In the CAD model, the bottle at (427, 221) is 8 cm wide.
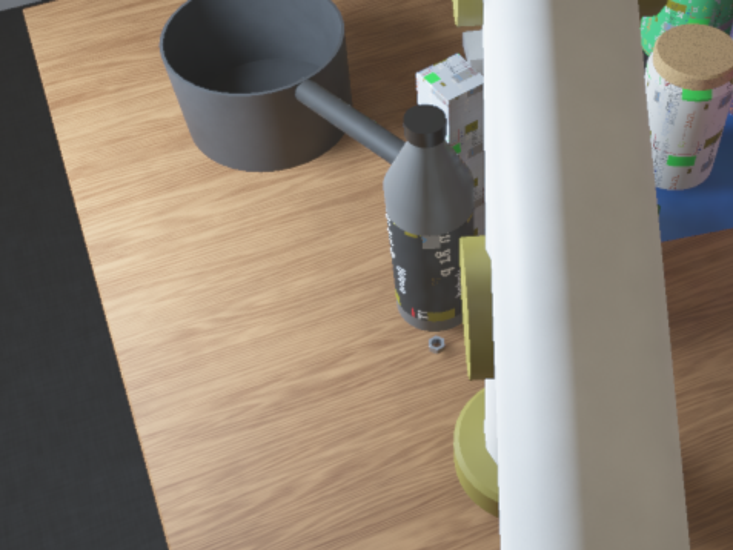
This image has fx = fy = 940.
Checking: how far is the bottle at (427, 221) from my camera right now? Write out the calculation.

Real size = 8.0 cm (given)
Opposite edges: (388, 218), (474, 218)
Size in pixels = 474 - 388 = 86 px
Depth = focal length * real size / size in pixels = 940 * 8.0 / 86 = 87.4 cm
